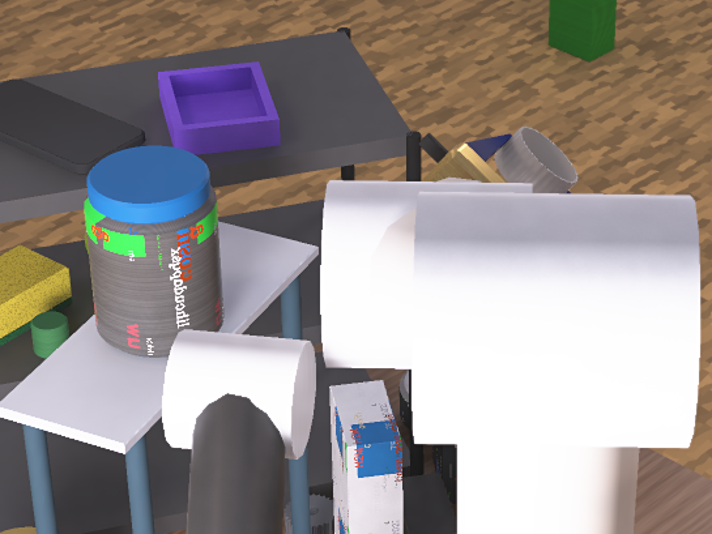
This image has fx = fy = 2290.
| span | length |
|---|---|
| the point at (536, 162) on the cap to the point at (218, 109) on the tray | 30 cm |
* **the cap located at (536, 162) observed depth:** 152 cm
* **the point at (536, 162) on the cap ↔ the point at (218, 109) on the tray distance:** 30 cm
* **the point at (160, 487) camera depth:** 183 cm
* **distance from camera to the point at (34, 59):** 404 cm
